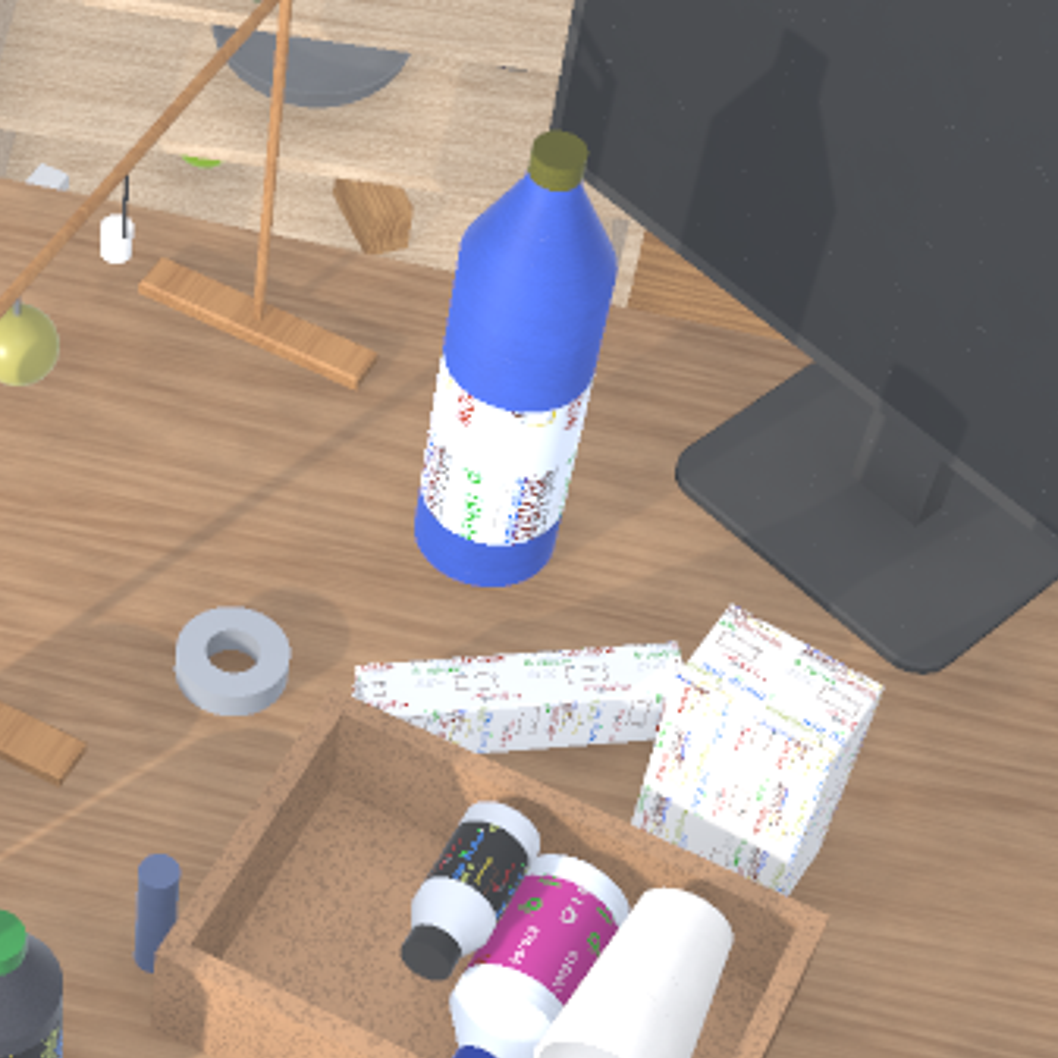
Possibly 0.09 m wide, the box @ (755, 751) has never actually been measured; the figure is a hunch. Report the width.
0.1 m
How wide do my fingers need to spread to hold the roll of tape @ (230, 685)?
0.06 m
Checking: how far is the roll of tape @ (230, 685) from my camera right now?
1.62 m
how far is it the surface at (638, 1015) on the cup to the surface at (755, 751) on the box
0.16 m
